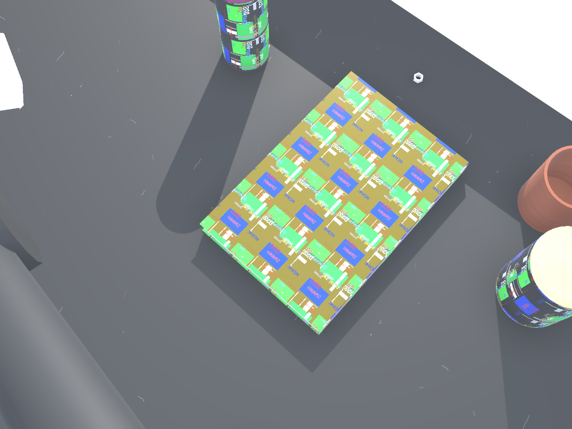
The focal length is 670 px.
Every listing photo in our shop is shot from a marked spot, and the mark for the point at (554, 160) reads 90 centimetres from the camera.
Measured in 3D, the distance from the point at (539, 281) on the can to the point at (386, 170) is 26 centimetres.
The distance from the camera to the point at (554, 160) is 90 centimetres.
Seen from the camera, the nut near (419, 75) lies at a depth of 101 centimetres.
